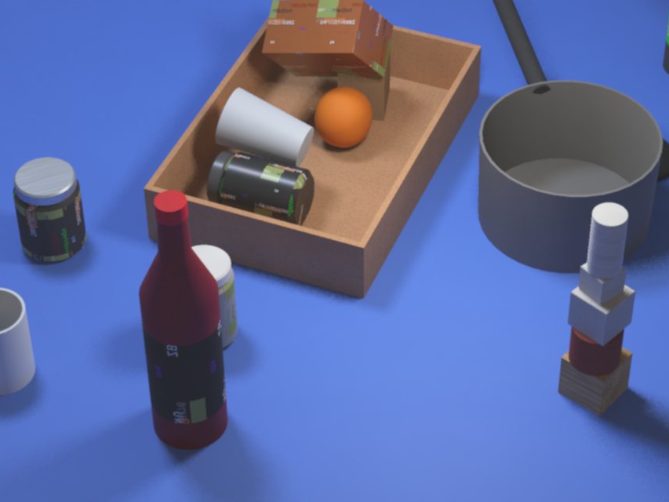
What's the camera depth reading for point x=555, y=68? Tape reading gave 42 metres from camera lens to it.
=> About 2.39 metres, going by the photo. Is 42 metres a typo?
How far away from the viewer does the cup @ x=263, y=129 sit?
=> roughly 2.15 metres
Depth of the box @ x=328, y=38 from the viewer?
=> roughly 2.21 metres
